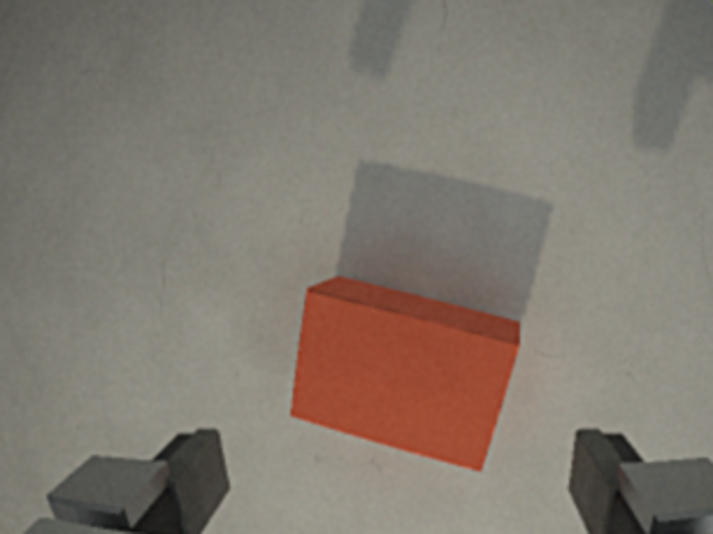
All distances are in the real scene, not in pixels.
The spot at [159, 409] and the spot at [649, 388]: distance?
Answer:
approx. 0.242 meters
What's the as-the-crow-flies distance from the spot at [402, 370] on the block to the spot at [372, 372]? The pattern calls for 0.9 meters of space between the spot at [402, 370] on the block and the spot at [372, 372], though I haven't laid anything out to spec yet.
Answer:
approx. 0.011 meters
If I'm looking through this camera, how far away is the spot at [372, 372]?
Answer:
approx. 0.168 meters
